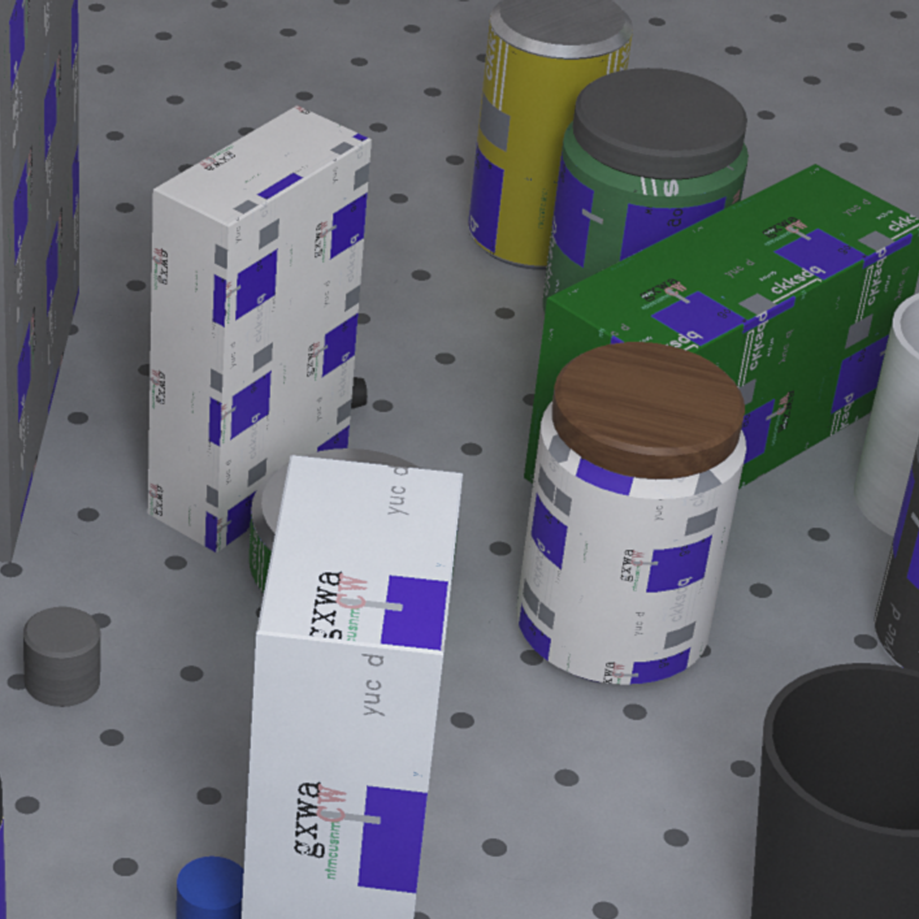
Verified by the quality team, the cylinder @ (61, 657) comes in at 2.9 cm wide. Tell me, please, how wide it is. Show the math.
Actual size ≈ 2.9 cm (given)
Answer: 2.9 cm
